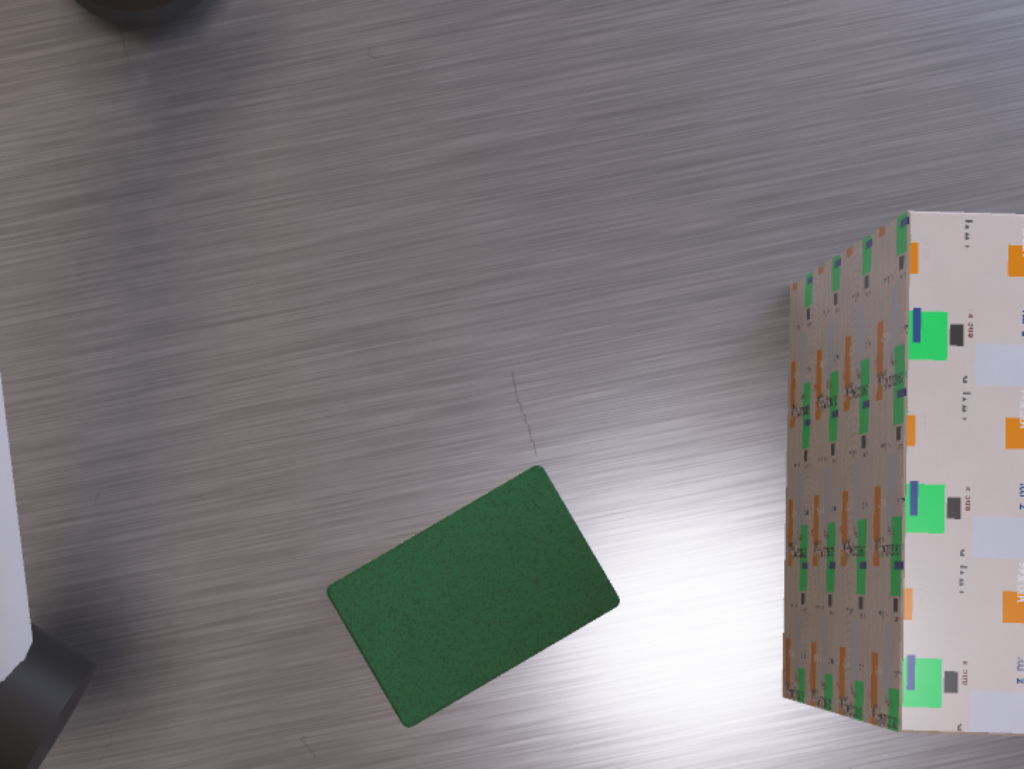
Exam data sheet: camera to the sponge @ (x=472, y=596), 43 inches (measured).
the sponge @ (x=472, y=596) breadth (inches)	3
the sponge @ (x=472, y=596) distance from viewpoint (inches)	43
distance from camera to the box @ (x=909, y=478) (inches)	35
